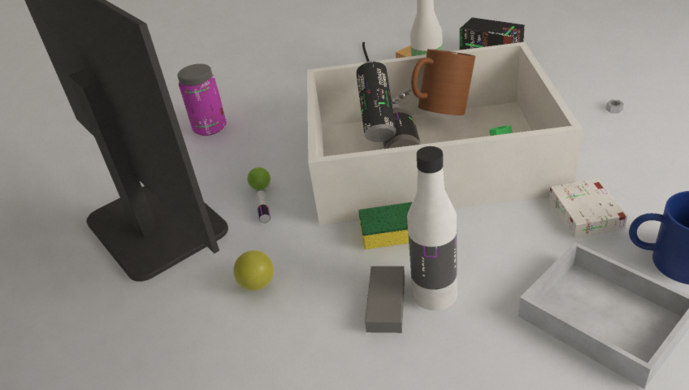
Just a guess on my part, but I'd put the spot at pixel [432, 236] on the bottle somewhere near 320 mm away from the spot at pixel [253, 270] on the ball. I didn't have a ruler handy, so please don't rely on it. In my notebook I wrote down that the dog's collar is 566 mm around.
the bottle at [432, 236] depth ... 748 mm
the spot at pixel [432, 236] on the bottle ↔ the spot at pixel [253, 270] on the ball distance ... 260 mm
